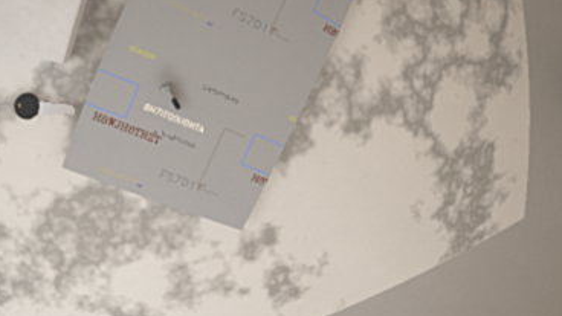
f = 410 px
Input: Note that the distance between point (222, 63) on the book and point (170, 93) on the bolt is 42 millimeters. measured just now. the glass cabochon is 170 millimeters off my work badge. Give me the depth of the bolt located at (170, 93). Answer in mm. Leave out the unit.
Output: 265
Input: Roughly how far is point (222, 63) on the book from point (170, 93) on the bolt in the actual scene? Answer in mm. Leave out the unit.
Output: 42
